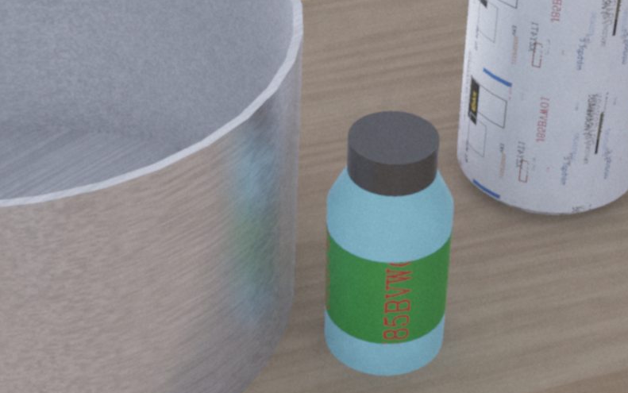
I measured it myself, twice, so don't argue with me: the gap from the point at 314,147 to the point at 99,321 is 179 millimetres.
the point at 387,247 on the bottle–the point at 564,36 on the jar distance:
99 millimetres
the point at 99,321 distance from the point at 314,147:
179 millimetres
